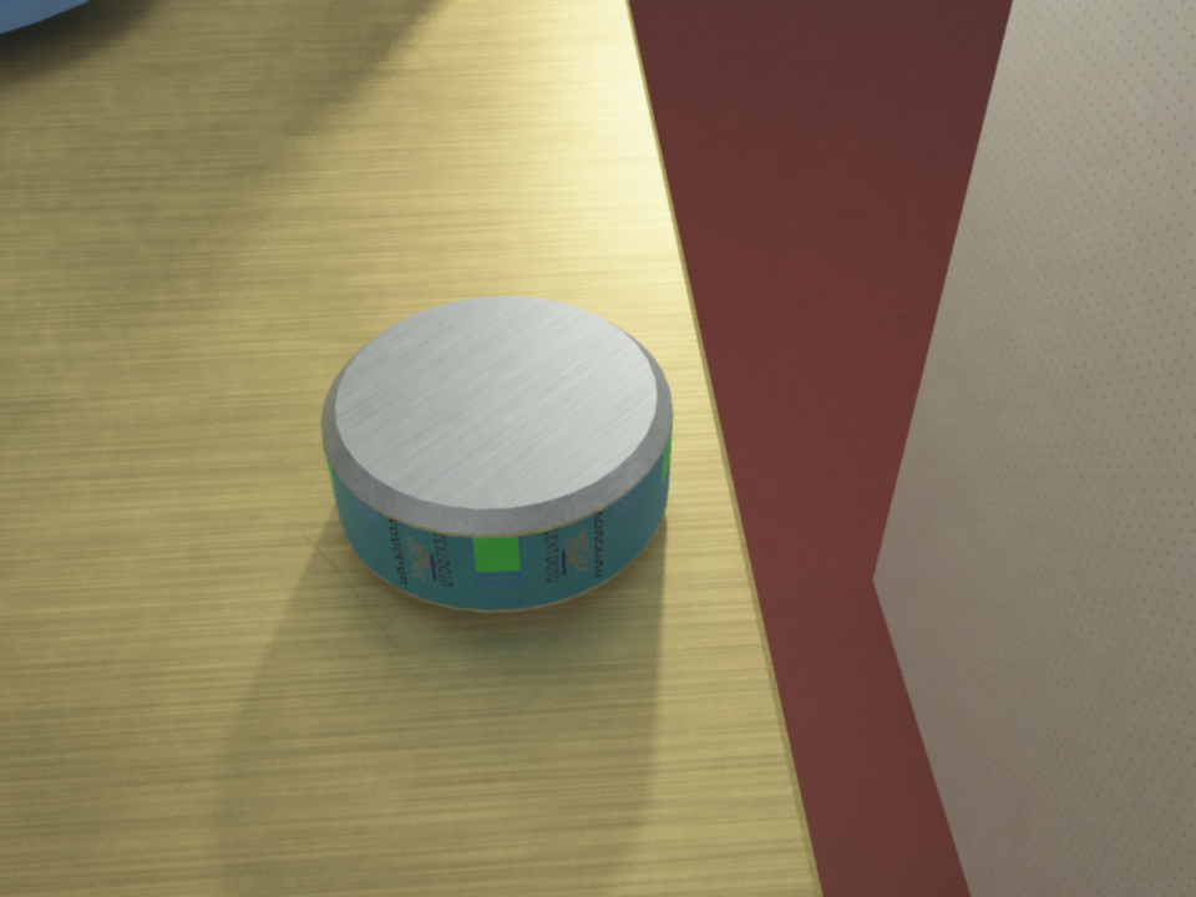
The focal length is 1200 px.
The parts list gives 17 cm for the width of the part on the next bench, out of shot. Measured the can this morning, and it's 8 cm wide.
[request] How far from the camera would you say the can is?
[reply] Around 27.2 cm
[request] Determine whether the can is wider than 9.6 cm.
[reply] No
